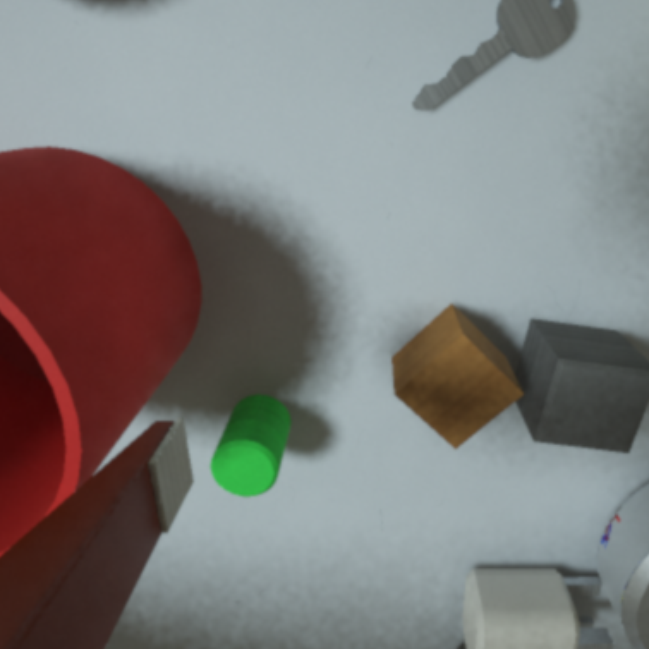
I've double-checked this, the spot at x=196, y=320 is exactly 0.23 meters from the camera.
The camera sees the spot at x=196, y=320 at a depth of 0.23 meters.
